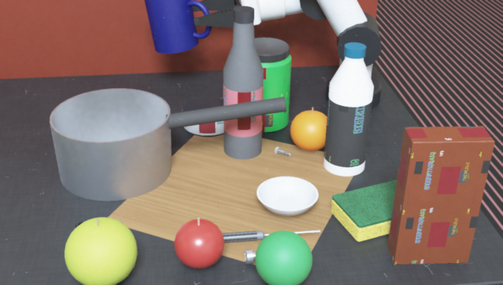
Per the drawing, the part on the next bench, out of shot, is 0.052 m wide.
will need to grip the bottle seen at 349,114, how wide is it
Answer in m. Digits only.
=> 0.06
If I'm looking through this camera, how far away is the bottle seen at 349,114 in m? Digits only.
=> 0.938
